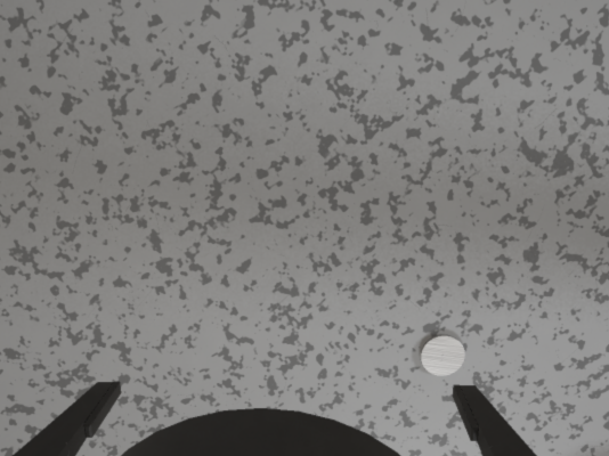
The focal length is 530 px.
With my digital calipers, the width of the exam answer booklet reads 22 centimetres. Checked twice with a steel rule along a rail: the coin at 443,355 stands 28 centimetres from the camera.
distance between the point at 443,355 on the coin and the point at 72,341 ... 20 centimetres.
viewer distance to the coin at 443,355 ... 28 centimetres.
